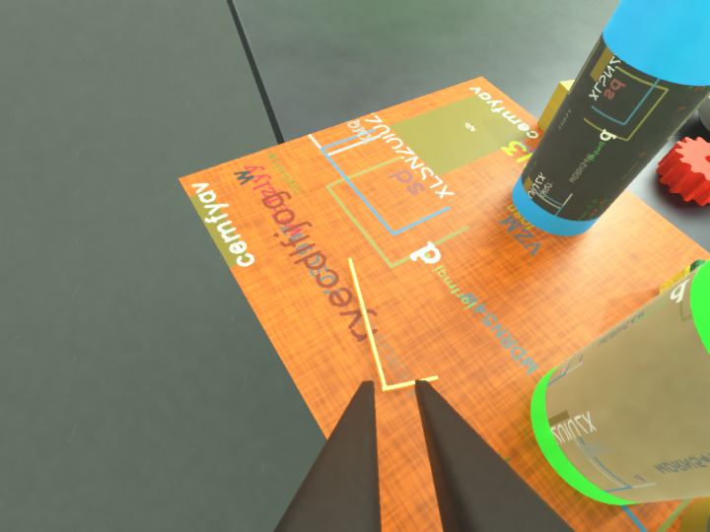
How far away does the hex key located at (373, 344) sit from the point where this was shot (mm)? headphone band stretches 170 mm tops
Roughly 207 mm.
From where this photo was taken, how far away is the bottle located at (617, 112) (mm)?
Roughly 195 mm.
